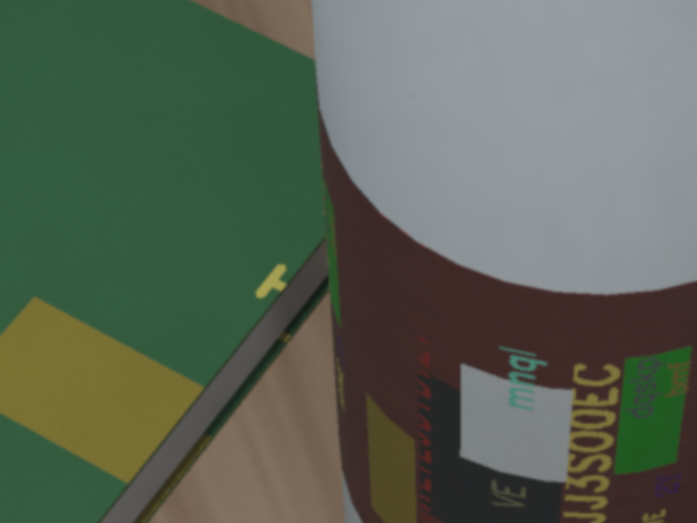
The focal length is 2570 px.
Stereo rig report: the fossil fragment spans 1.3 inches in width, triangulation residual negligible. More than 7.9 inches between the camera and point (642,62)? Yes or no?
Yes.
